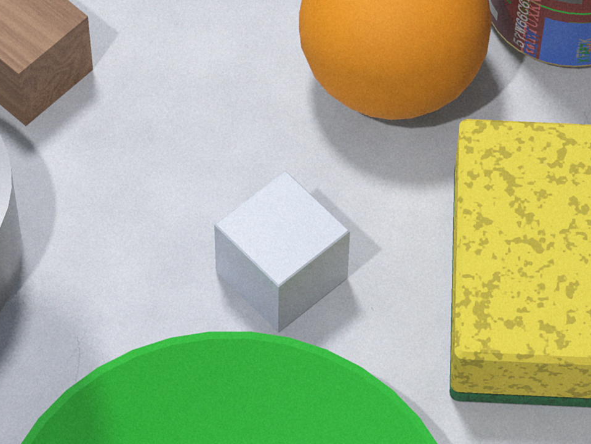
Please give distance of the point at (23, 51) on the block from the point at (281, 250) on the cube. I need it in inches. 5
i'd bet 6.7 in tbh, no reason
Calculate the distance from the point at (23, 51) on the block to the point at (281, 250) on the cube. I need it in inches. 5
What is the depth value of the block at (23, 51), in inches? 39.9
